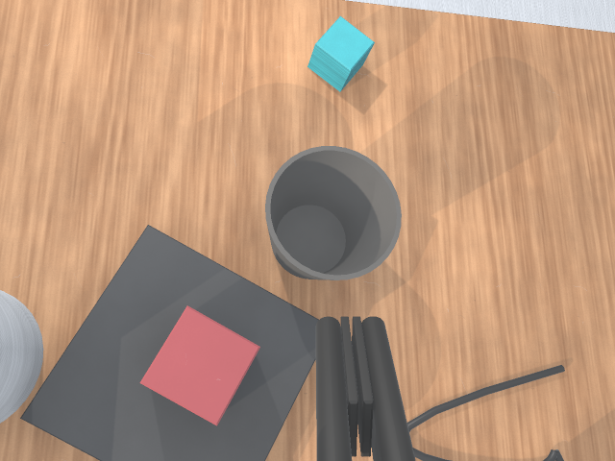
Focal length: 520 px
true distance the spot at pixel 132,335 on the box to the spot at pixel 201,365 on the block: 6.6 cm
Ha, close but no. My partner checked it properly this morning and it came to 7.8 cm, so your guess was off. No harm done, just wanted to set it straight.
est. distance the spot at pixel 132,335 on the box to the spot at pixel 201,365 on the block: 7.8 cm
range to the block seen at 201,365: 32.9 cm
